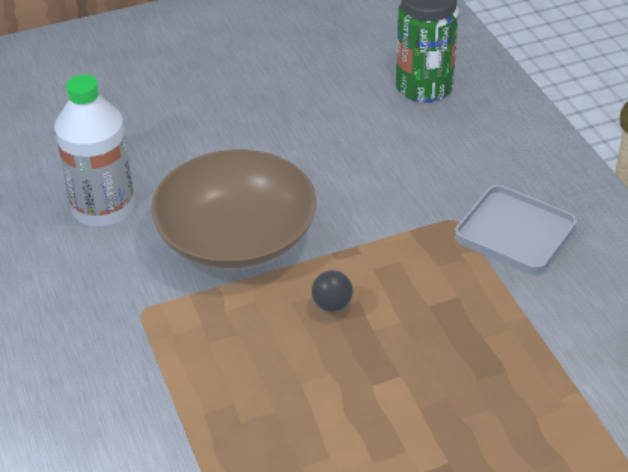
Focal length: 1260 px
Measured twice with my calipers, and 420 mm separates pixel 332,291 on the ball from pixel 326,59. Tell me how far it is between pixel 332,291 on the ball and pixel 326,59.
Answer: 420 mm
